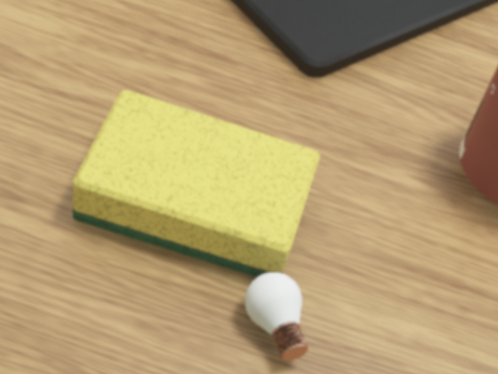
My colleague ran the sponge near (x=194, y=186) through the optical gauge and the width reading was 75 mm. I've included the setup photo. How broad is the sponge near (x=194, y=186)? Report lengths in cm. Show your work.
Physical size = 7.5 cm (your figure)
No estimate is needed, so the answer is 7.5 cm.
